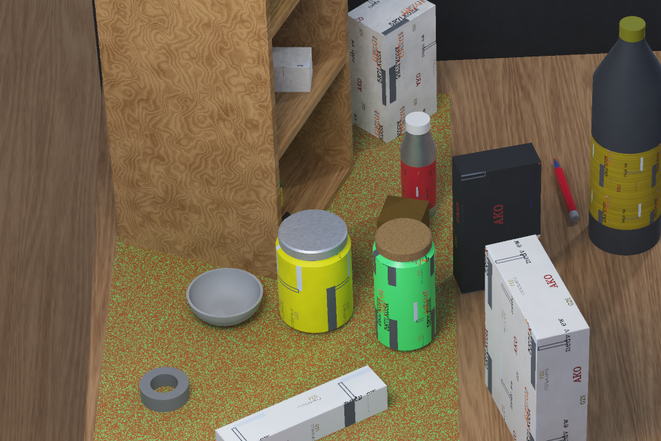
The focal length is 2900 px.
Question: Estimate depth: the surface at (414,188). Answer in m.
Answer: 3.55 m

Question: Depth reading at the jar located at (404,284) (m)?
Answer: 3.32 m

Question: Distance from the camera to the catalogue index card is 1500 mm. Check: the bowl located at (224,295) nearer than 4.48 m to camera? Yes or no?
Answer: yes

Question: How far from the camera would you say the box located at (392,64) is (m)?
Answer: 3.64 m

